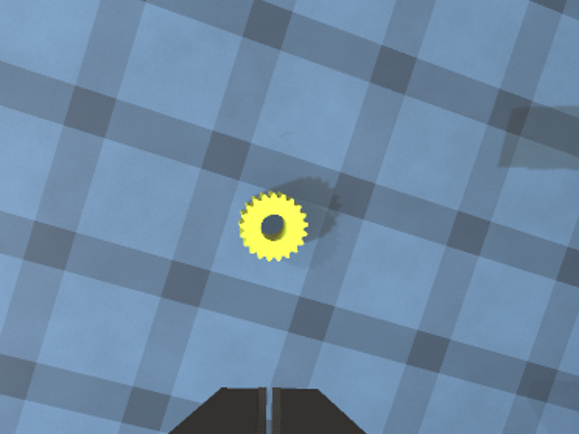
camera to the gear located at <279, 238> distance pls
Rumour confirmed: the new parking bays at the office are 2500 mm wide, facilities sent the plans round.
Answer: 196 mm
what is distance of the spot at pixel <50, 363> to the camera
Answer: 204 mm
